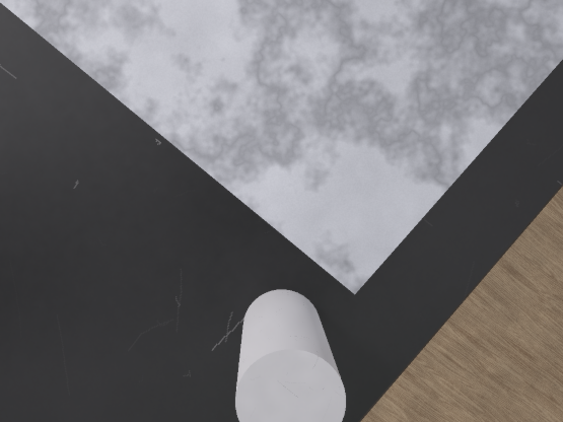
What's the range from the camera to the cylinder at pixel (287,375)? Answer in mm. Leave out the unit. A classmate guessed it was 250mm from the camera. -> 195
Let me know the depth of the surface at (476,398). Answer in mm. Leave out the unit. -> 1277
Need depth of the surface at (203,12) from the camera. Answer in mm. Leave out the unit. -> 266
